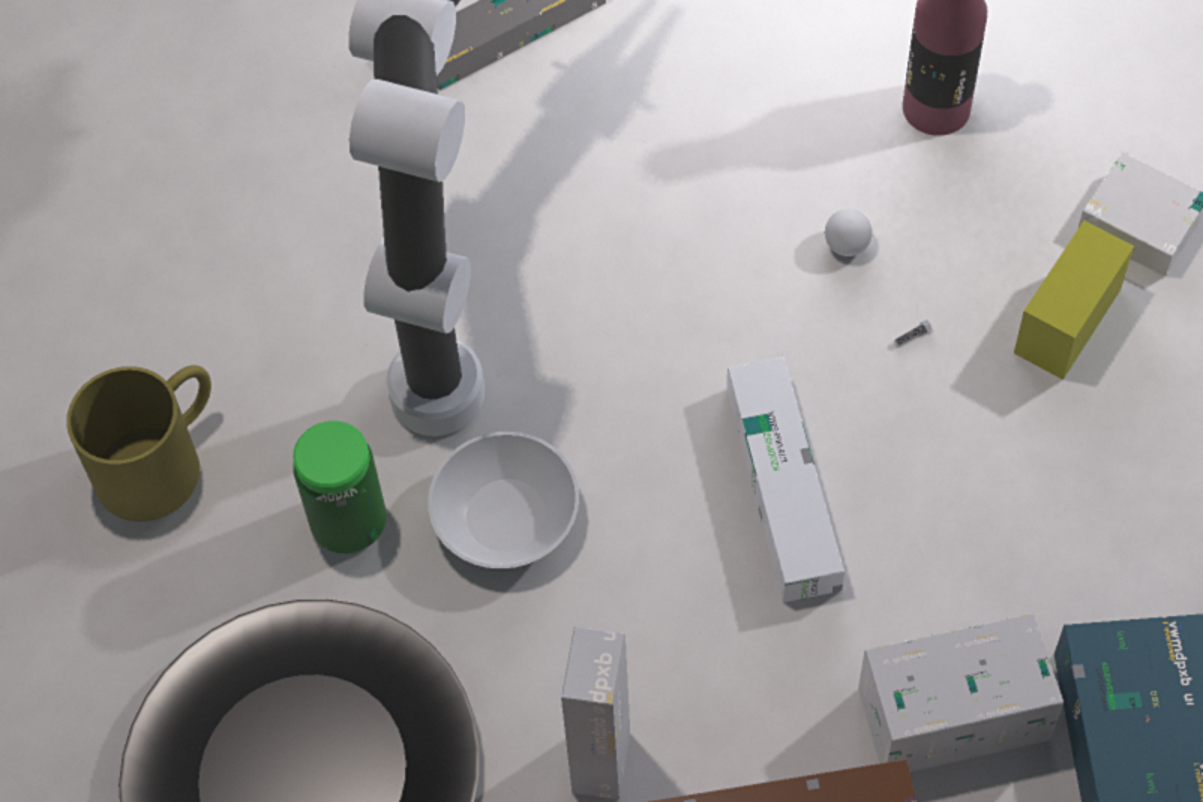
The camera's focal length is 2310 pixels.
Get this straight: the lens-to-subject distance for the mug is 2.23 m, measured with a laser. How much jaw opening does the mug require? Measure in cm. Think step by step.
Distance from the camera ≈ 223.0 cm (as stated)
Opposite edges: (74, 445), (193, 442)
Span in the image = √((193 - 74)² + (445 - 442)²) = 119 px
True span = distance from the camera × span in the image / focal length = 223.0 × 119 / 2310 = 11.5 cm
